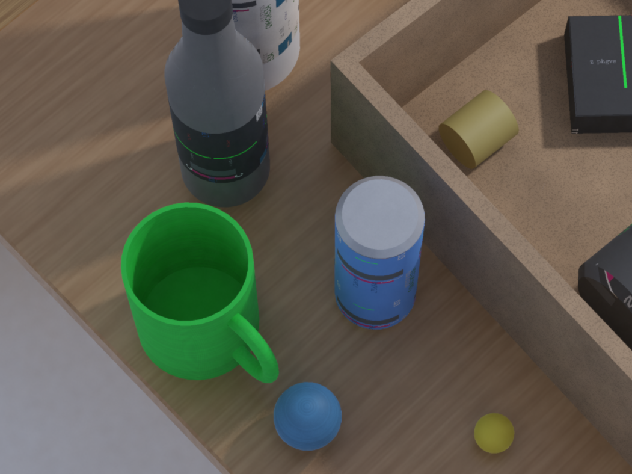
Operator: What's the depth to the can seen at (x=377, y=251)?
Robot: 112.6 cm
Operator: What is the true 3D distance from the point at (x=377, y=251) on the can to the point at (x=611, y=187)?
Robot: 22.8 cm
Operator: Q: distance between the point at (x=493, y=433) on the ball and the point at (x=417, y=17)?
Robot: 26.4 cm
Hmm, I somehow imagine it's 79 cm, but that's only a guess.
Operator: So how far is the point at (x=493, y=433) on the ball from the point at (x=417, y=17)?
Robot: 26.4 cm
